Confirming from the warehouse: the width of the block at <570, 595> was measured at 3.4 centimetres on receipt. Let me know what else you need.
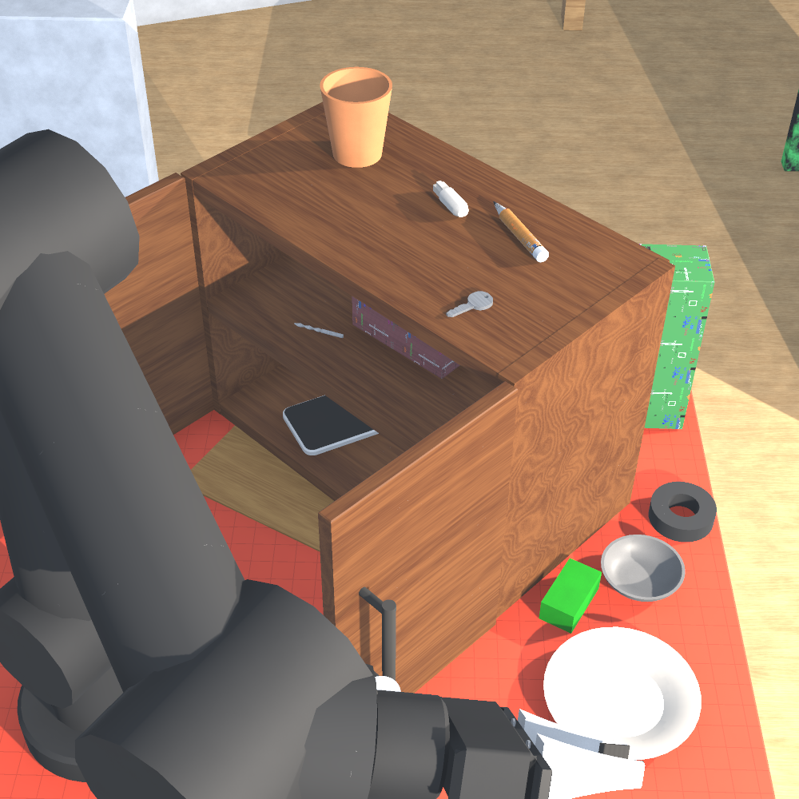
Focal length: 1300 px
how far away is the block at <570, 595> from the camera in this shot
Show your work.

Actual size = 3.4 cm (given)
Edge pixels: (552, 584), (587, 605)
Size in the image = √((587 − 552)² + (605 − 584)²) = 41 px
Distance = focal length × actual size ÷ size in the image = 1300 × 3.4 ÷ 41 = 107.8 cm
